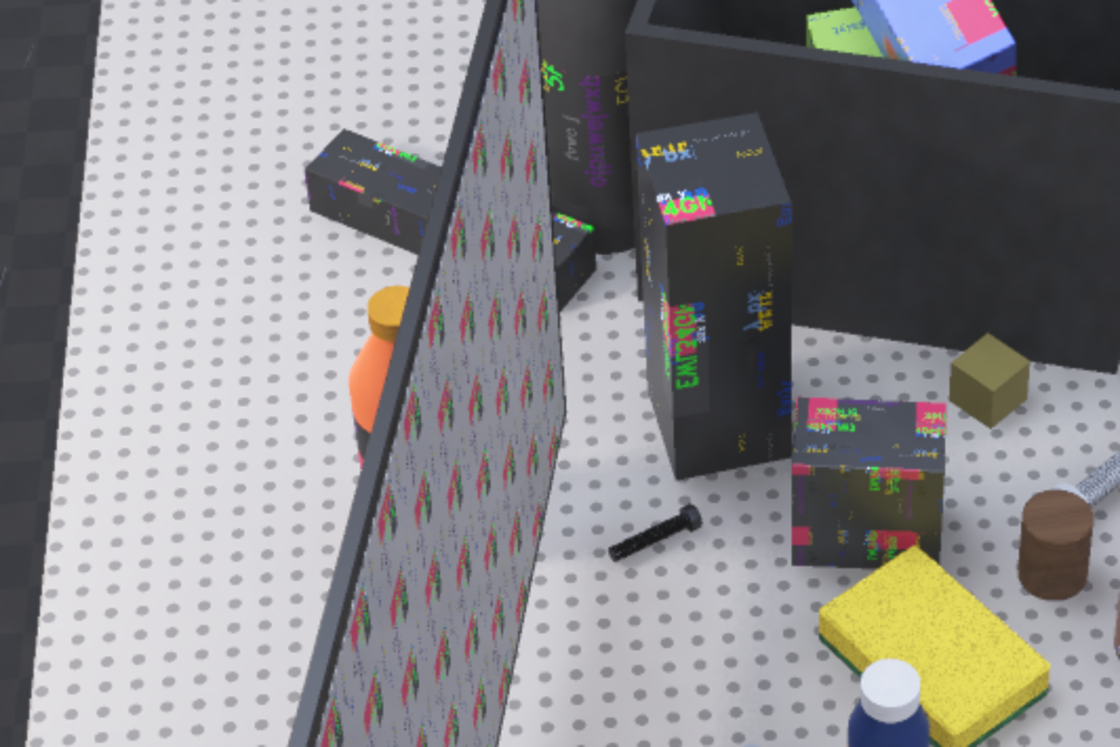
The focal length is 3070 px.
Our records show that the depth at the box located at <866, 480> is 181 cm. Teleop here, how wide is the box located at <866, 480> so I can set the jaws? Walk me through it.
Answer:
Distance from the camera ≈ 181.0 cm (given)
Endpoints: (791, 481), (943, 487)
Apparent size = √((943 − 791)² + (487 − 481)²) = 152 px
Physical size = distance from the camera × apparent size ÷ focal length = 181.0 × 152 ÷ 3070 = 9.0 cm
